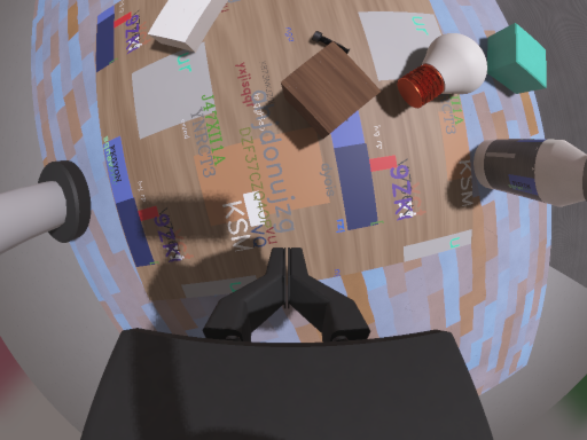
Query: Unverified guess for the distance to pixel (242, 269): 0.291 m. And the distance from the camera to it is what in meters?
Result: approximately 0.209 m
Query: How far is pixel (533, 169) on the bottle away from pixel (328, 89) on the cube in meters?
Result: approximately 0.148 m
